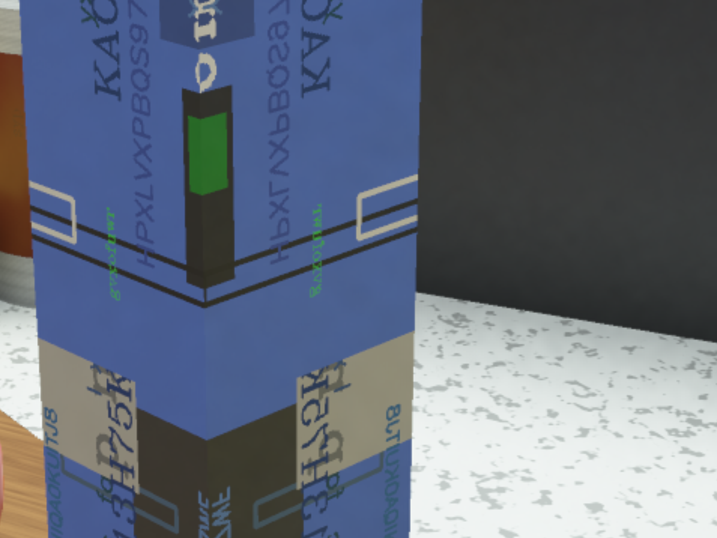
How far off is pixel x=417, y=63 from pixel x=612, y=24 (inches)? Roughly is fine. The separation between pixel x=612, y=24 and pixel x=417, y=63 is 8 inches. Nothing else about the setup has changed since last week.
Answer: 8 inches
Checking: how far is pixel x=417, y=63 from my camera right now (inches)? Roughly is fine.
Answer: 10 inches
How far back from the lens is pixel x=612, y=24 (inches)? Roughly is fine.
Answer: 18 inches
